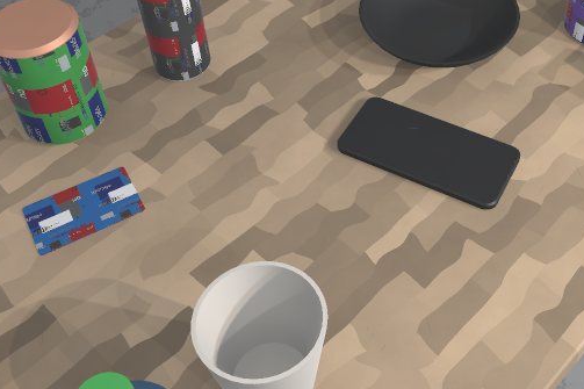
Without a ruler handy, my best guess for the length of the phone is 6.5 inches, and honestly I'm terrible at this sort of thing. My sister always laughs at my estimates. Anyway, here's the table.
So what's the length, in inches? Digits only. 5.7
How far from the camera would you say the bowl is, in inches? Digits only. 32.4
